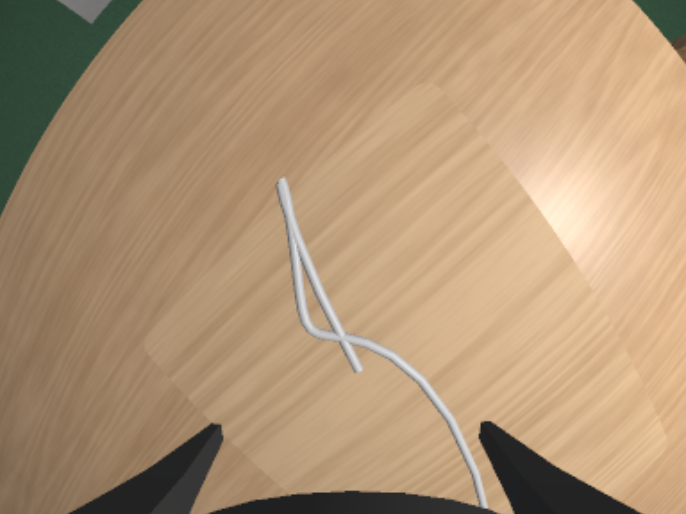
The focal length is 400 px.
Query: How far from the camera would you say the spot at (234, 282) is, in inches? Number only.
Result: 10
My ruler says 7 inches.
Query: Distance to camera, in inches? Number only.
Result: 7
